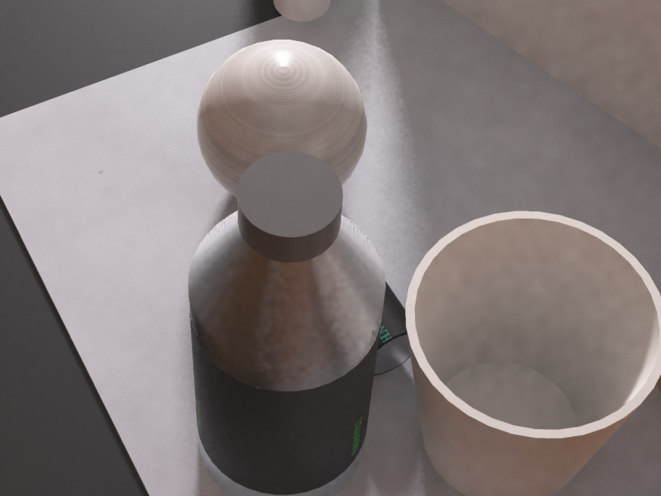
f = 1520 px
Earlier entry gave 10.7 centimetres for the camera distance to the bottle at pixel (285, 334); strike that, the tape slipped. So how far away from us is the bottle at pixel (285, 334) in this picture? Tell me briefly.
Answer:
About 44.7 centimetres.
